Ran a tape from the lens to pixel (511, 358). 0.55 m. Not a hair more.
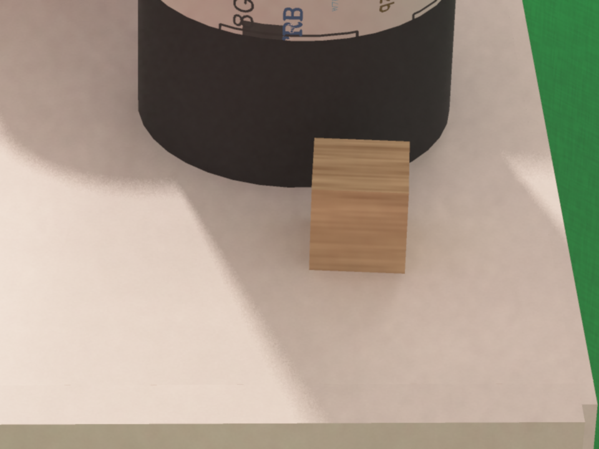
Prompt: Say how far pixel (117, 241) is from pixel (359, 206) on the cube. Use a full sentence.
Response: From pixel (359, 206) on the cube to pixel (117, 241) it is 0.042 m.

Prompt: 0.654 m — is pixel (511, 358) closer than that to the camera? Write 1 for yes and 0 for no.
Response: 1

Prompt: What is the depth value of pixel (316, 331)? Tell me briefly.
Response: The camera is separated from pixel (316, 331) by 0.555 m.

